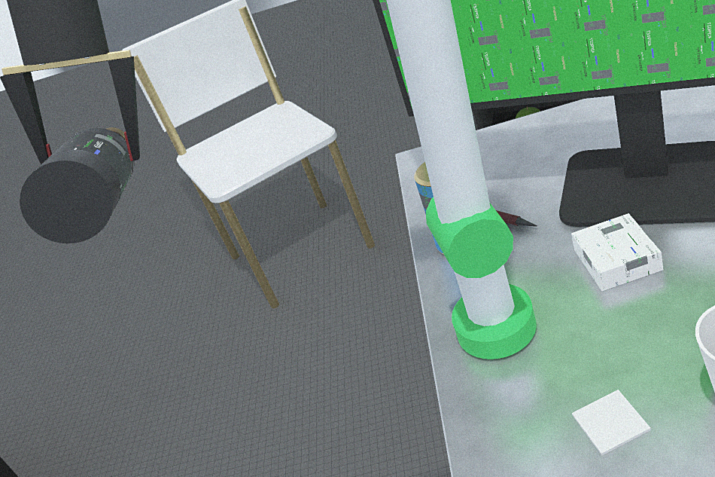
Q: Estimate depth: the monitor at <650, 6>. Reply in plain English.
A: Maybe 829 mm.
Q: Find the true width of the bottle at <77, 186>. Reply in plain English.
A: Maybe 58 mm.
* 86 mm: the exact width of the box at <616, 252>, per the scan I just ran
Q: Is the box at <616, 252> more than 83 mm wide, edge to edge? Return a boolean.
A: true
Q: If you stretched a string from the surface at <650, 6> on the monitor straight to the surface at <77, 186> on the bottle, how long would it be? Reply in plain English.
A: It comes to 668 mm.
